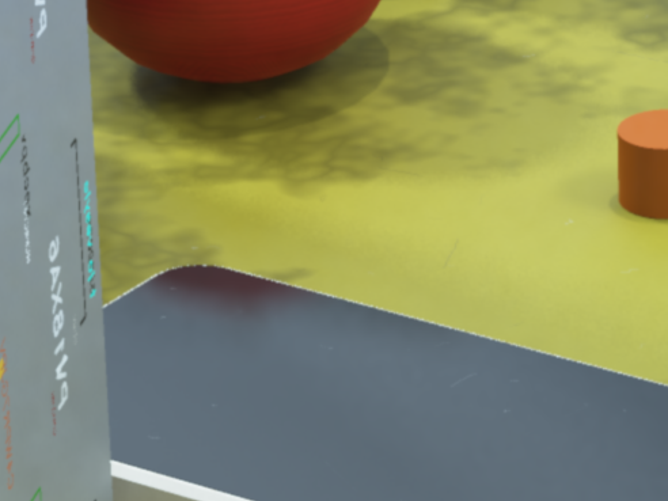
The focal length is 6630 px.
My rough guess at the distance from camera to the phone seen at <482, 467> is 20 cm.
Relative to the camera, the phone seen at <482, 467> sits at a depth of 110 cm.
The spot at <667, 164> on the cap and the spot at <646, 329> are 5 cm apart.
